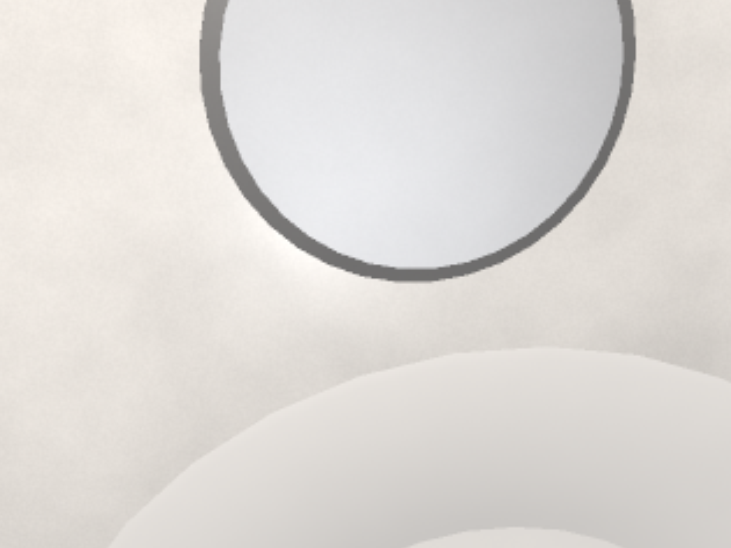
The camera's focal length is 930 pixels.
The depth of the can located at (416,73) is 17.9cm.
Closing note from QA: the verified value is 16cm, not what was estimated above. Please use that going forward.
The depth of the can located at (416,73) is 16cm.
